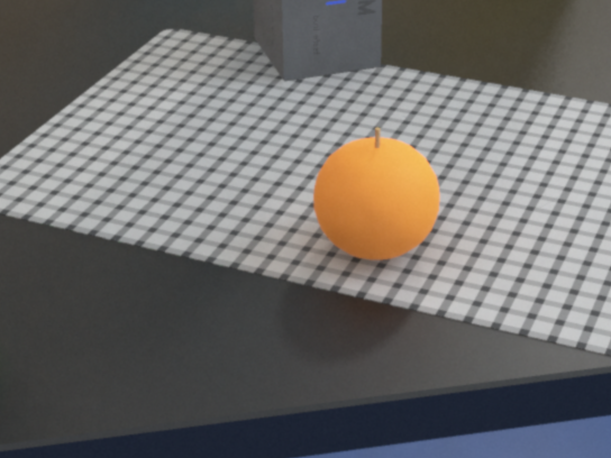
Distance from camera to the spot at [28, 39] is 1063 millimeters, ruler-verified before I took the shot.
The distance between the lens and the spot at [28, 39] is 1063 millimeters.
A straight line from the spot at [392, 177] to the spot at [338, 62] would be 264 millimeters long.
